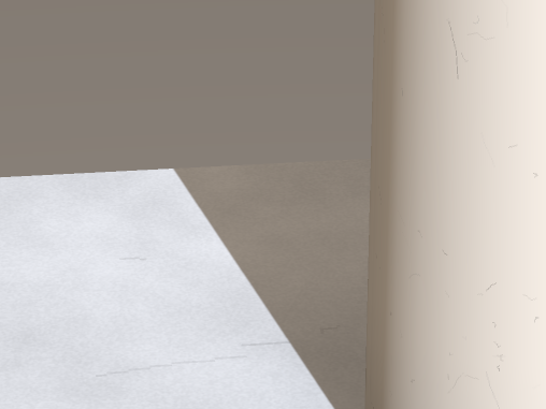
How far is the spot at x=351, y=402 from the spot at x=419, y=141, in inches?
3.2
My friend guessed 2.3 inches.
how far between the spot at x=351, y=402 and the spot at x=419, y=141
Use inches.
3.2
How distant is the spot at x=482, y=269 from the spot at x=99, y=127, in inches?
79.6
